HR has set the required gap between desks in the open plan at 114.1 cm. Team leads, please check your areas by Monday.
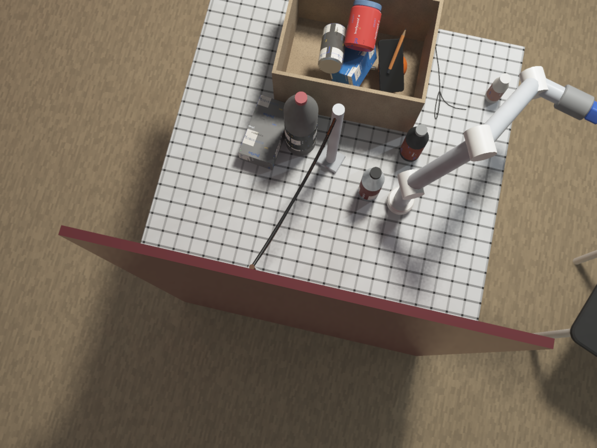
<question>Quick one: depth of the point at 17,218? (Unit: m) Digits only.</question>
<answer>2.73</answer>
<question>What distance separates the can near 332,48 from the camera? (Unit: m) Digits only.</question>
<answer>1.69</answer>
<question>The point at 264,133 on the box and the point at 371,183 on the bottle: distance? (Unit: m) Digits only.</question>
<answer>0.34</answer>
